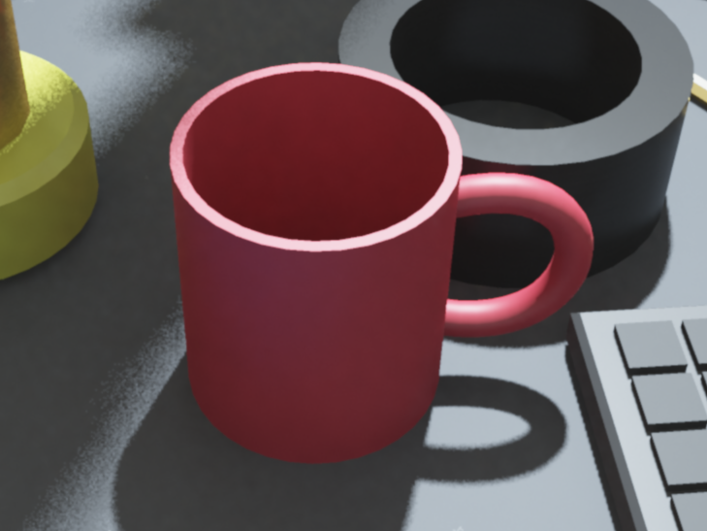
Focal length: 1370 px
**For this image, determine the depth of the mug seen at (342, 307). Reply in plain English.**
Maybe 31.8 cm.

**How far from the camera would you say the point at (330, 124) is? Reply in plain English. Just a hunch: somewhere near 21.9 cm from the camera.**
The camera is 36.5 cm from the point at (330, 124).

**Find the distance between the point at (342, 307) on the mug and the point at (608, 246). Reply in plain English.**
It comes to 11.8 cm.

